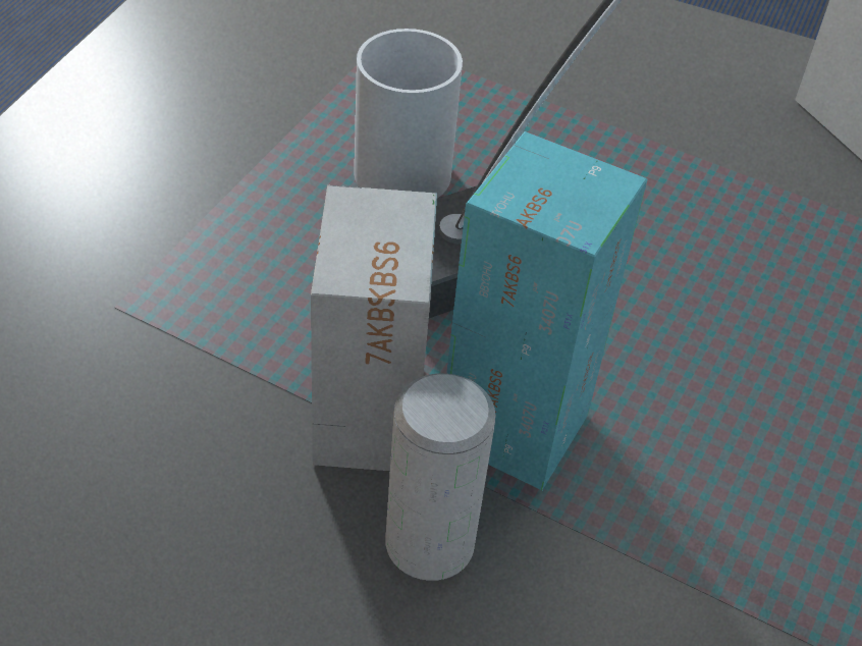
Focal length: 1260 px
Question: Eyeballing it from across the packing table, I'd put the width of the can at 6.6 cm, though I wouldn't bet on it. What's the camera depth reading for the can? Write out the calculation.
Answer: Physical size ≈ 5.0 cm
Opposite edges: (390, 473), (484, 480)
Apparent size = sqrt((484 - 390)^2 + (480 - 473)^2) = 94 px
Distance from the camera = focal length * physical size / apparent size = 1260 * 5.0 / 94 = 67.0 cm
